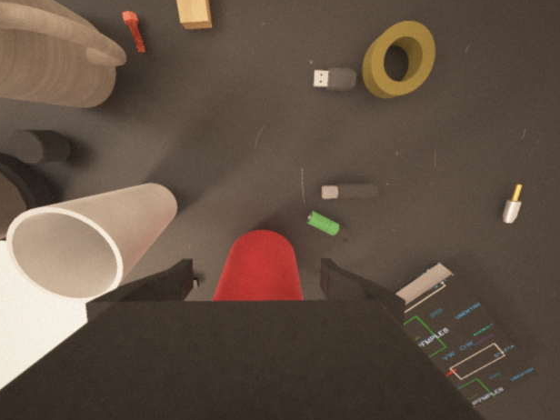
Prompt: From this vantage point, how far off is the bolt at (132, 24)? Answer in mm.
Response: 172 millimetres.

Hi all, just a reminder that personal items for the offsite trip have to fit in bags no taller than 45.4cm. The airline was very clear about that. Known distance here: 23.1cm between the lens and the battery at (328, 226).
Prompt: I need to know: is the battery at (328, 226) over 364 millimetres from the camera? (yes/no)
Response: No.

